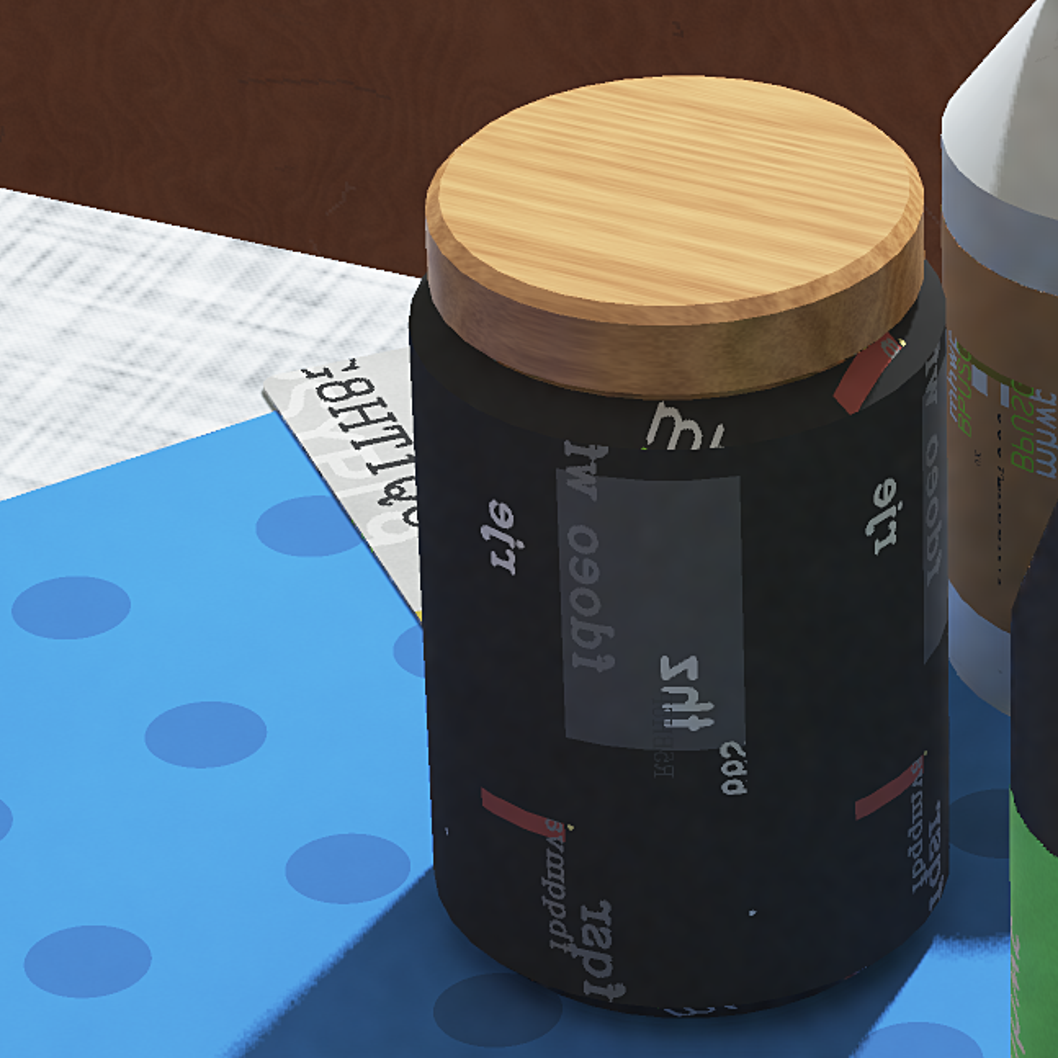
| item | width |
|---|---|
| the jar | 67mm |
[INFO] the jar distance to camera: 981mm
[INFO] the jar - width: 67mm
